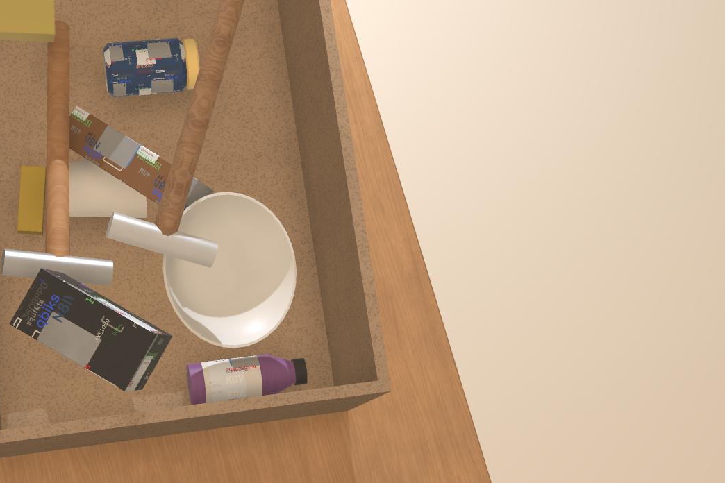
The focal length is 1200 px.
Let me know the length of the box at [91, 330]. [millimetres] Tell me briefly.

About 142 mm.

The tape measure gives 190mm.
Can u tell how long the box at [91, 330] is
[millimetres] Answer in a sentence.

It's 190 mm, as stated.

